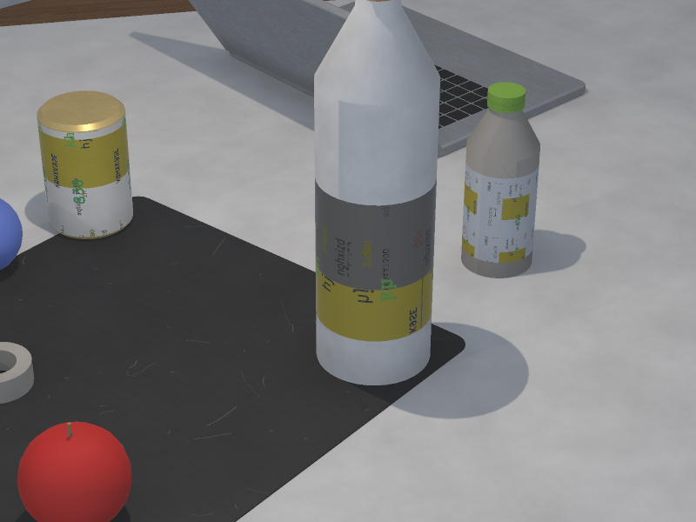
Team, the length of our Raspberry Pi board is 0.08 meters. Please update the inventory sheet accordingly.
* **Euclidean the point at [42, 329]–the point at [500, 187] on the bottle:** 0.382 meters
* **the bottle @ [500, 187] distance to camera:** 1.276 meters
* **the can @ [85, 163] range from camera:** 1.328 meters
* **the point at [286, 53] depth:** 1.556 meters
